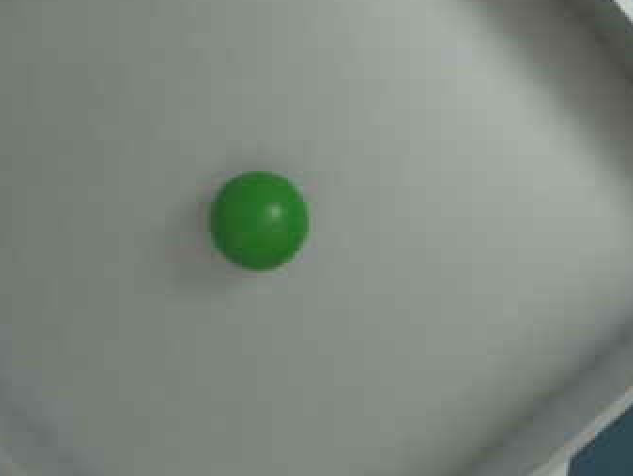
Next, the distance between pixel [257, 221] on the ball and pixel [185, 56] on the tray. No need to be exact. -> Straight line: 8 centimetres.
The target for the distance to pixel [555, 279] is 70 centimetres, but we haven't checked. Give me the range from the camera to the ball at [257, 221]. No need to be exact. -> Depth: 33 centimetres.
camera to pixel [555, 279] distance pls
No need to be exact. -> Somewhere near 38 centimetres.
